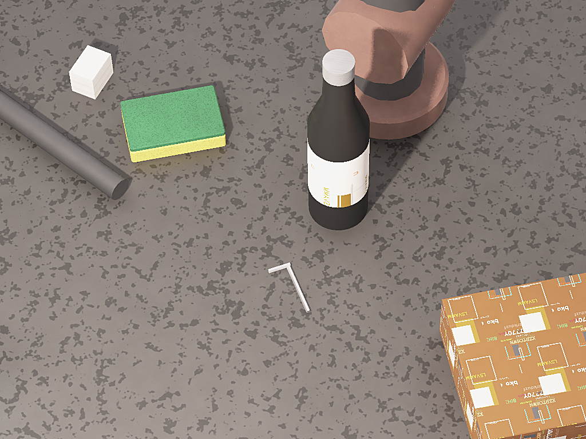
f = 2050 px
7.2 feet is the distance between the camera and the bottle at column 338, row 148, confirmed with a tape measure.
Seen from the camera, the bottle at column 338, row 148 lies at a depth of 7.2 feet.
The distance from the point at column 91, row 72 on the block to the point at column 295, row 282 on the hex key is 1.2 feet.
